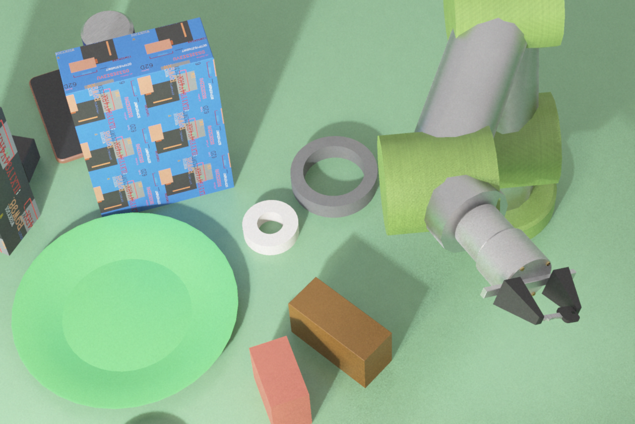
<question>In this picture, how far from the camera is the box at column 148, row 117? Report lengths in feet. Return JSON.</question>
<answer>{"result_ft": 5.3}</answer>
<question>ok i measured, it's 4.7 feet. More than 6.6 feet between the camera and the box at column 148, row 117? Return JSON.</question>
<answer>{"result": false}</answer>
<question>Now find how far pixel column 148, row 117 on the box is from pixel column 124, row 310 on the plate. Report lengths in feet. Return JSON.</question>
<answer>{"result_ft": 0.7}</answer>
